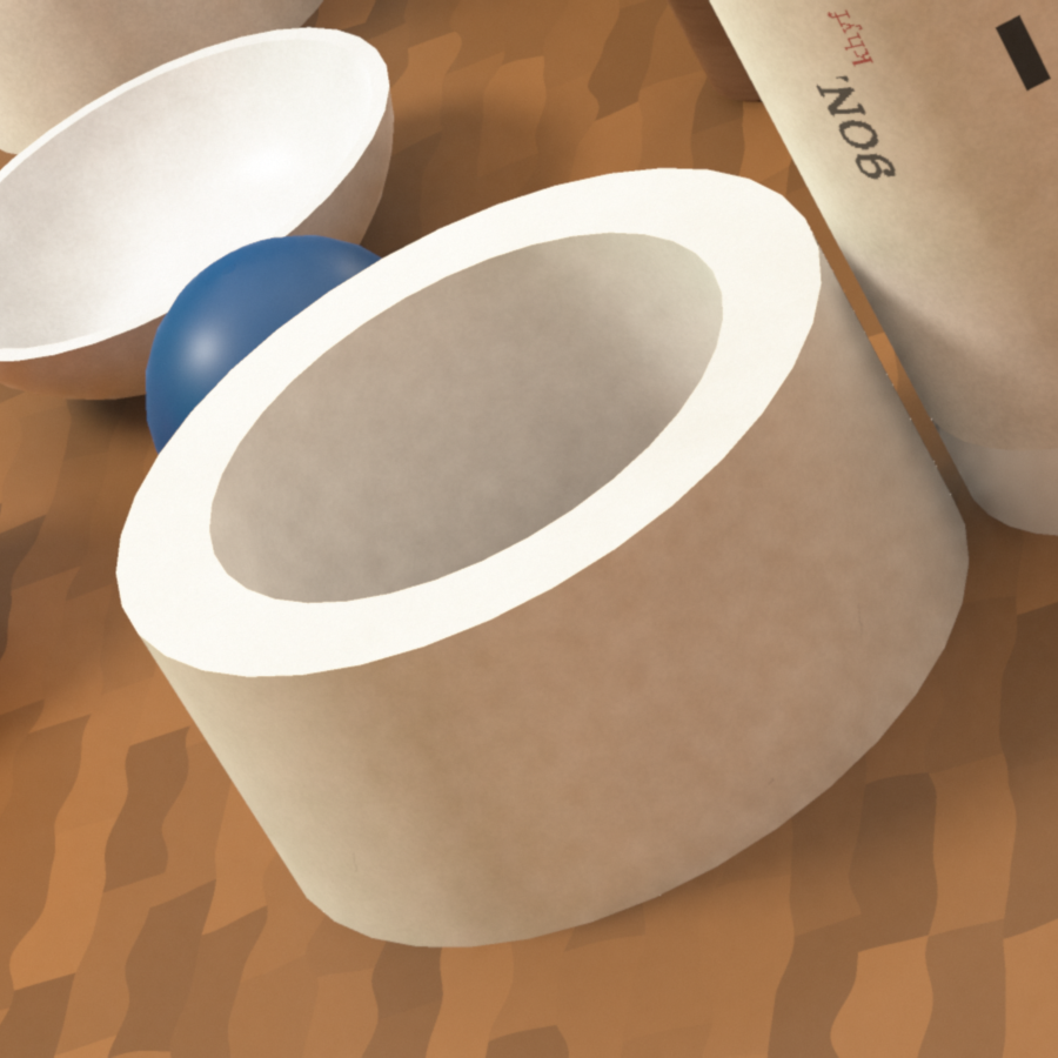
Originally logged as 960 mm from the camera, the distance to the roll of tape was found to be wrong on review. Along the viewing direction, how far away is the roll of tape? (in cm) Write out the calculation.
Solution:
True span ≈ 10.1 cm
Edges: (224, 764), (878, 358)
Span in the image = √((878 - 224)² + (764 - 358)²) = 770 px
Focal length ≈ 5470 px
Distance = focal length · true span / span in the image = 5470 · 10.1 / 770 = 71.7 cm
